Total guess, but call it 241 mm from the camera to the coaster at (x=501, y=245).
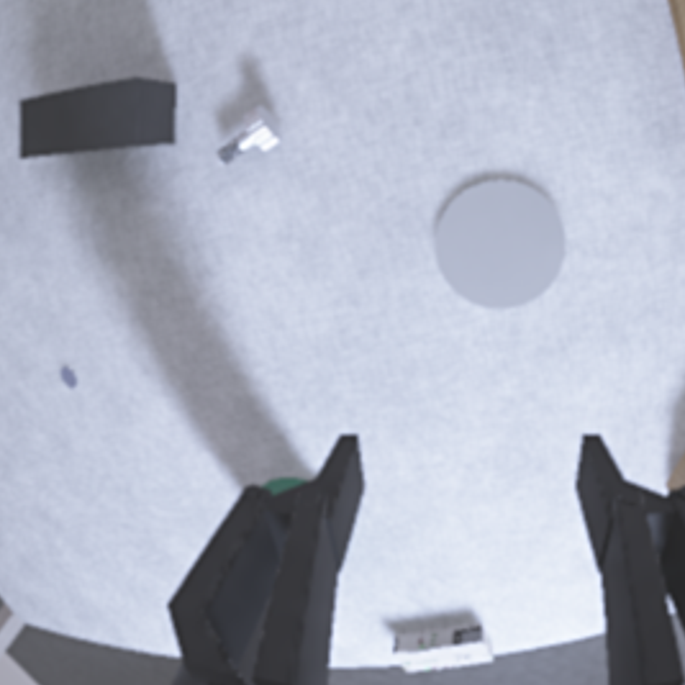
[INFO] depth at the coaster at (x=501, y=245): 313 mm
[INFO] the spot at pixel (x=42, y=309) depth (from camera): 434 mm
